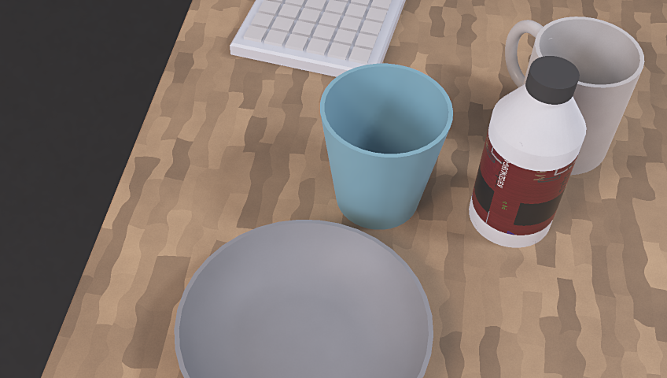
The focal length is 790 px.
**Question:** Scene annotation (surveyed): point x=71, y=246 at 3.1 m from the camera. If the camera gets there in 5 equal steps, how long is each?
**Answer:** It works out to 0.62 m.

